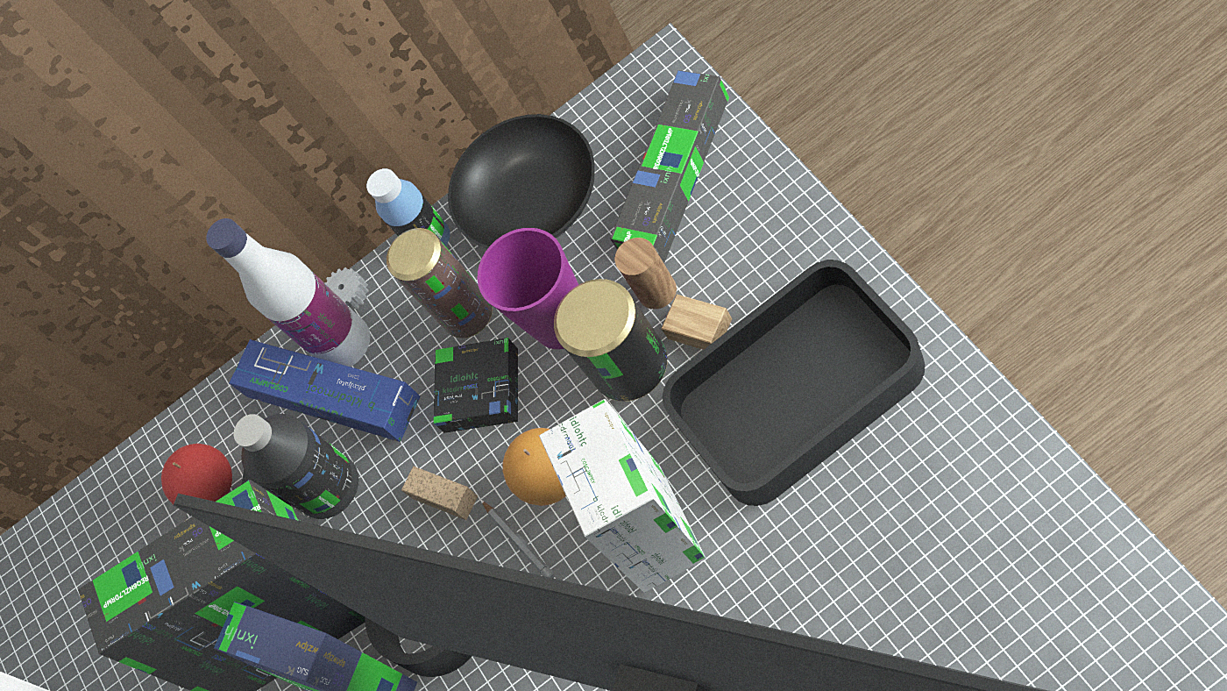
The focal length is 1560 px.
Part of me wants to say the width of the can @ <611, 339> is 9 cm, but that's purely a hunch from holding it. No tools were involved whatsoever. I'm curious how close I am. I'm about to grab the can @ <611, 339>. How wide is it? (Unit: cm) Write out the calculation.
Depth ≈ 134.4 cm
Edges: (577, 363), (645, 317)
Apparent size = √((645 - 577)² + (363 - 317)²) = 82 px
Physical size = depth · apparent size / focal length = 134.4 · 82 / 1560 = 7.1 cm
